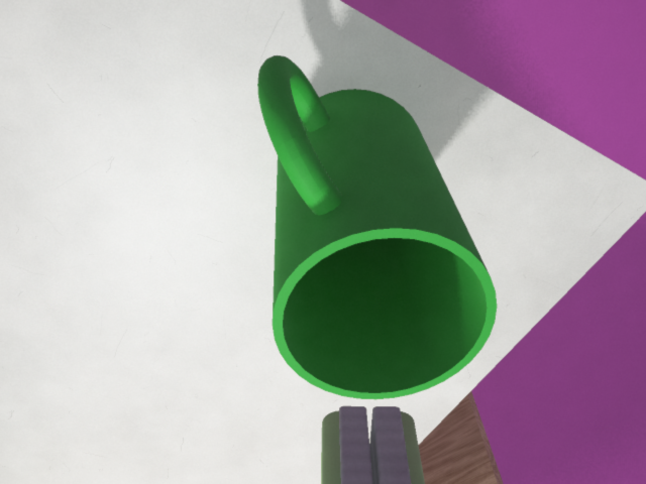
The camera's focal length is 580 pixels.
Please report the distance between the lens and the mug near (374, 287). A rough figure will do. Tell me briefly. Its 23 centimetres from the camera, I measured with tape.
The camera is 23 centimetres from the mug near (374, 287).
